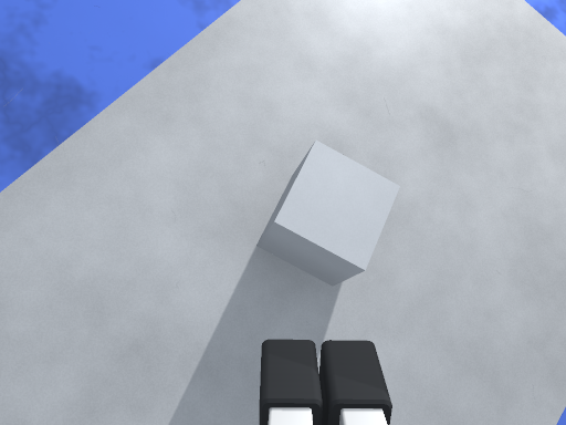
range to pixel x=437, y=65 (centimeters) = 31.8
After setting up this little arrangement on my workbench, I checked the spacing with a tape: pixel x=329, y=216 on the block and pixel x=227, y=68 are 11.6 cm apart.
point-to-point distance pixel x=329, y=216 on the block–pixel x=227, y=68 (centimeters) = 11.6
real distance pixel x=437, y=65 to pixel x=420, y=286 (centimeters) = 14.2
